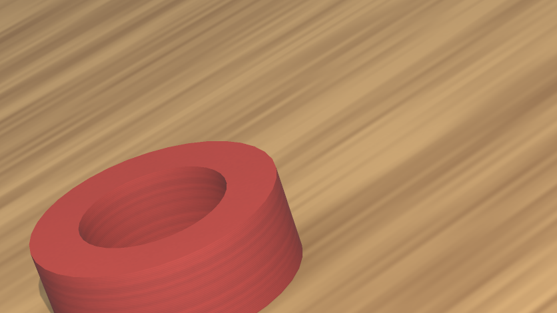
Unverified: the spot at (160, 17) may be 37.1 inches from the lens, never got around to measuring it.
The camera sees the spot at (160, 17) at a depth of 23.1 inches.
